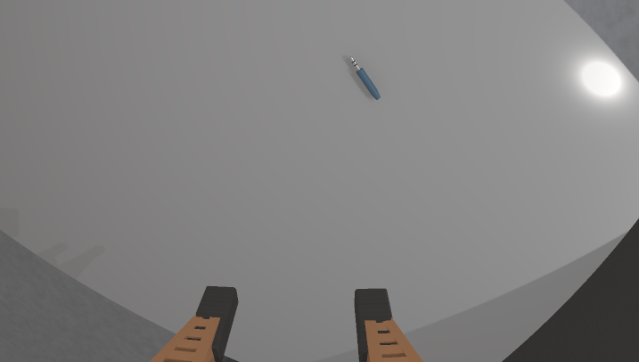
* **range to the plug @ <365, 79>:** 33.4 cm
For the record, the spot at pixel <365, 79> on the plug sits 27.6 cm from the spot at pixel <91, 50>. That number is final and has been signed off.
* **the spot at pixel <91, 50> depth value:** 33.2 cm
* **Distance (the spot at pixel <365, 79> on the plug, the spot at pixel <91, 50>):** 27.6 cm
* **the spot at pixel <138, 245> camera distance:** 43.3 cm
